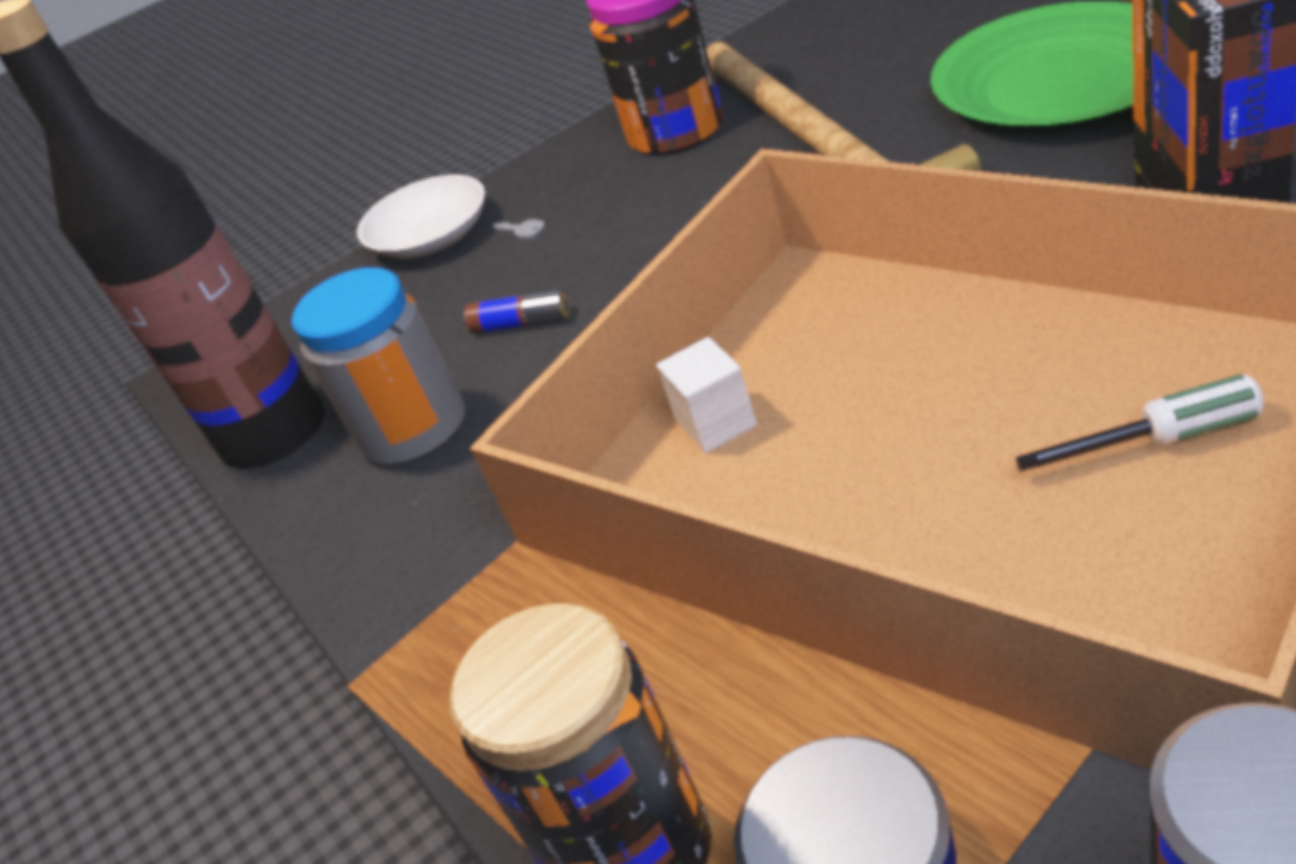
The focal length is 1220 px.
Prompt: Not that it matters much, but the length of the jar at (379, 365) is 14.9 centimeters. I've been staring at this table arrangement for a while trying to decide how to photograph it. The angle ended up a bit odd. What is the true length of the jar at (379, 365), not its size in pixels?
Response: 14.9 centimeters

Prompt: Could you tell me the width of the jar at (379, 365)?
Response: about 8.7 centimeters

